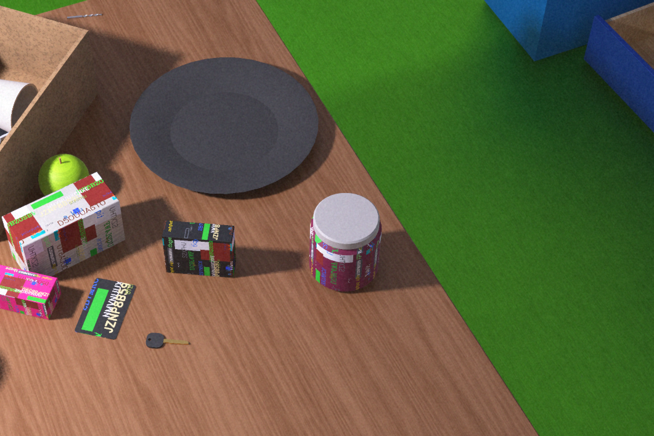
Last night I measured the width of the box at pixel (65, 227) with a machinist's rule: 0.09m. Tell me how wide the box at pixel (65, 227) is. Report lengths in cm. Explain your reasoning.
Actual span = 9.0 cm (given)
So the width is 9.0 cm.
